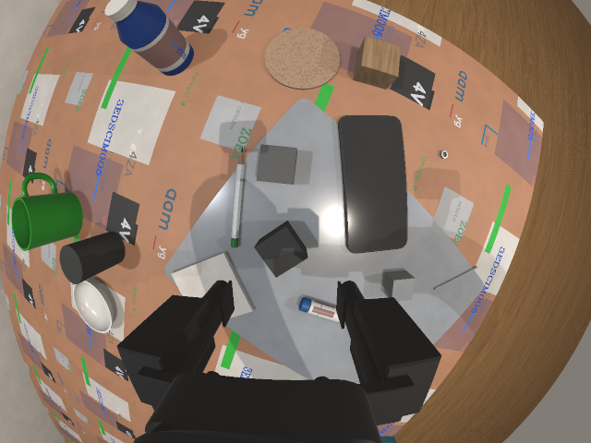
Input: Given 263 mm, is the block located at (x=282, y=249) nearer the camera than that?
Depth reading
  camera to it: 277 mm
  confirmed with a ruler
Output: No.
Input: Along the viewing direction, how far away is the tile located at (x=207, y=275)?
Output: The scene depth at the tile located at (x=207, y=275) is 320 mm.
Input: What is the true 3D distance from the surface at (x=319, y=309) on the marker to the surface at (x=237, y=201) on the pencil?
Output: Going straight from the surface at (x=319, y=309) on the marker to the surface at (x=237, y=201) on the pencil covers 179 mm.
